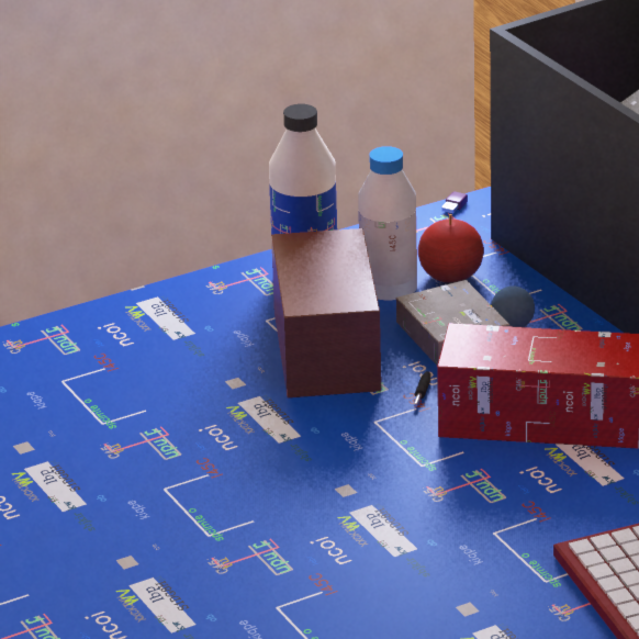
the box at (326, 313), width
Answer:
Roughly 9 centimeters.
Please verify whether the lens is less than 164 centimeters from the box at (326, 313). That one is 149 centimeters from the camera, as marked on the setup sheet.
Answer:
yes
